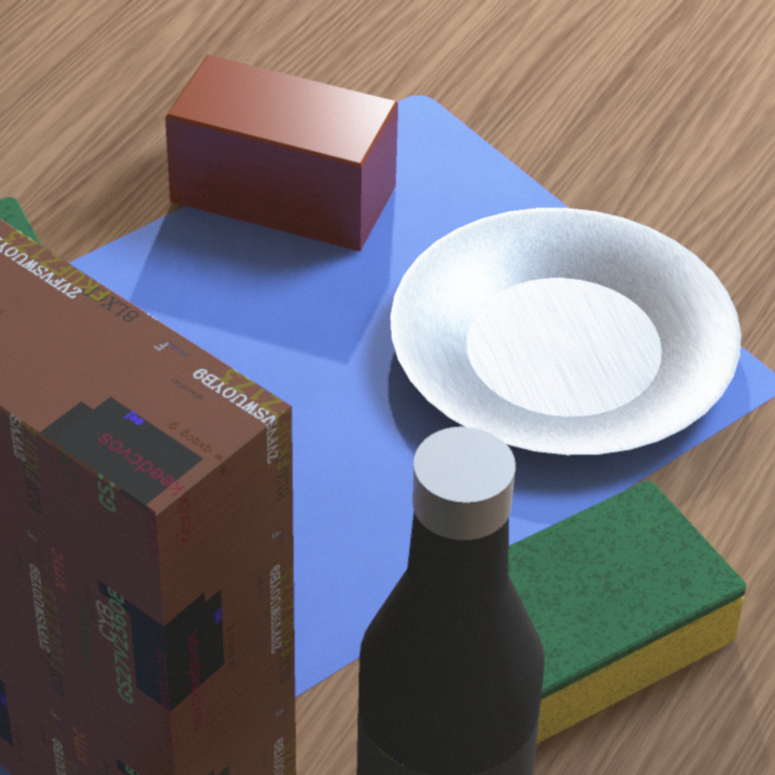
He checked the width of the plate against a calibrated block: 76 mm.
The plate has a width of 76 mm.
